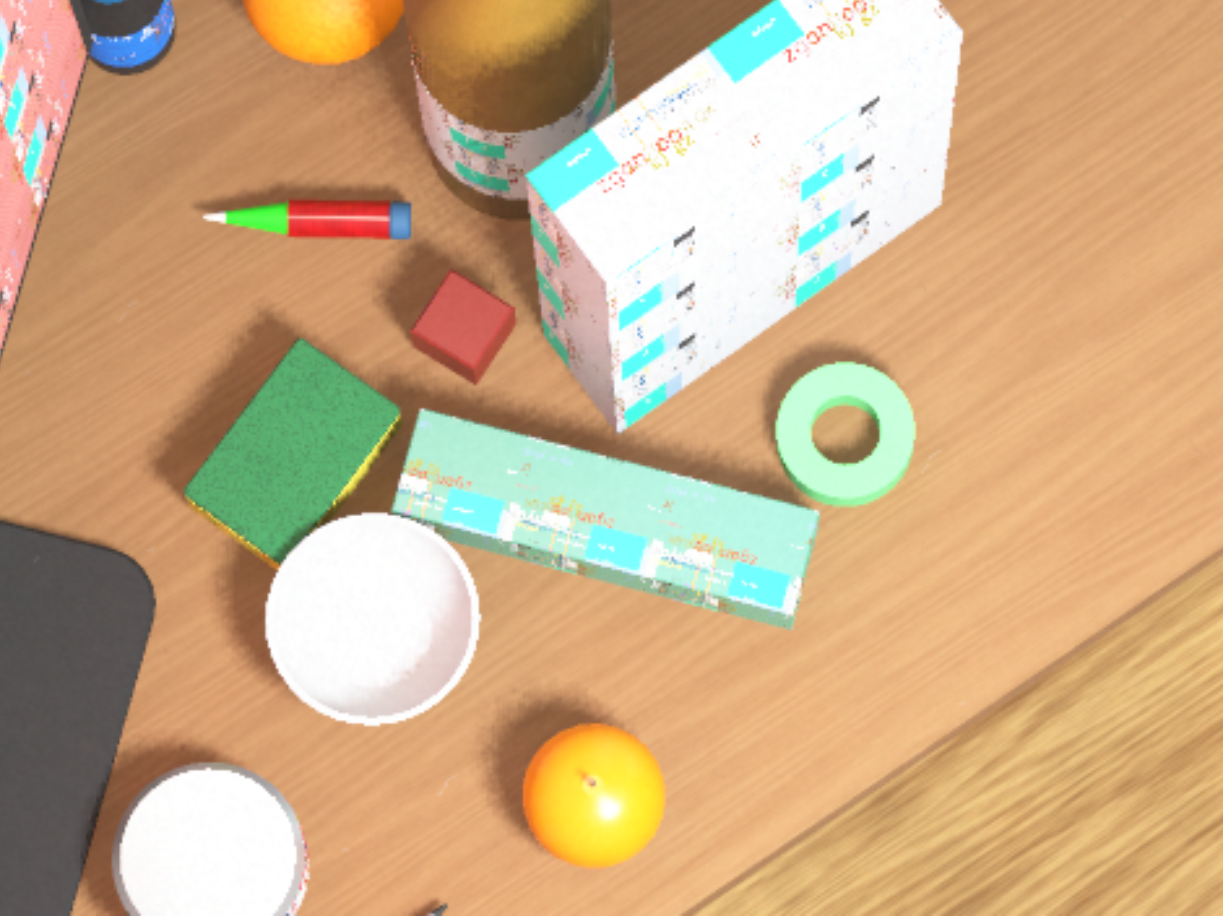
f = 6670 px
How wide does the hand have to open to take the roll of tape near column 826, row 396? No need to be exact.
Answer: Approximately 6 cm
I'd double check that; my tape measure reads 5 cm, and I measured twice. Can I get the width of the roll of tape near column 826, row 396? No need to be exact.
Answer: 5 cm
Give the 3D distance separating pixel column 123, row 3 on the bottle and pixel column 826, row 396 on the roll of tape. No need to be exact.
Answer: Approximately 30 cm
